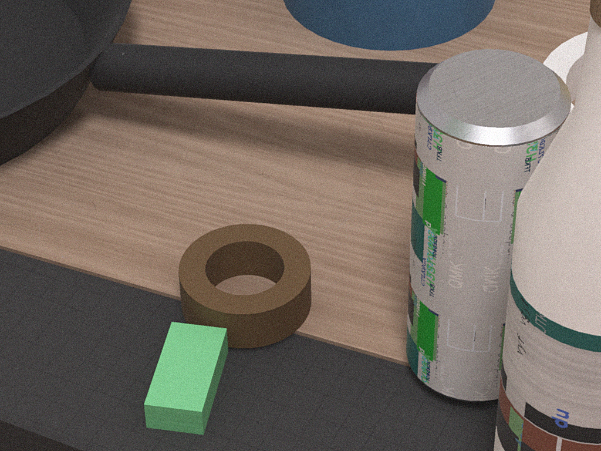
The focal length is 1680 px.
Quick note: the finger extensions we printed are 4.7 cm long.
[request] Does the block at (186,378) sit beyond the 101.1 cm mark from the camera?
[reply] No.
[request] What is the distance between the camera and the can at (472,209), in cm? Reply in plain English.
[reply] It's about 57.8 cm away.
